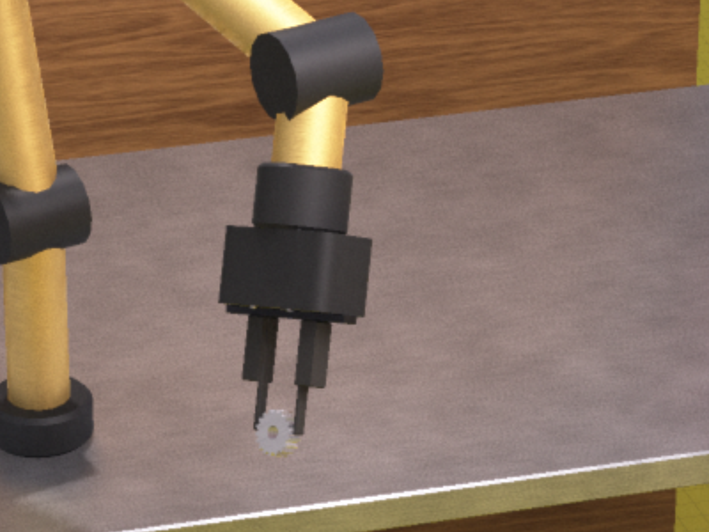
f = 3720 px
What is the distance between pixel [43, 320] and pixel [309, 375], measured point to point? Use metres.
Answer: ~0.37 metres
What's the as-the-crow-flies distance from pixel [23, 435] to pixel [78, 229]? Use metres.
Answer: ~0.17 metres
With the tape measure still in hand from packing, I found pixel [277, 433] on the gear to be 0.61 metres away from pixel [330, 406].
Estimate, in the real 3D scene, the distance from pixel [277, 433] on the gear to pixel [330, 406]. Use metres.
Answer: 0.61 metres
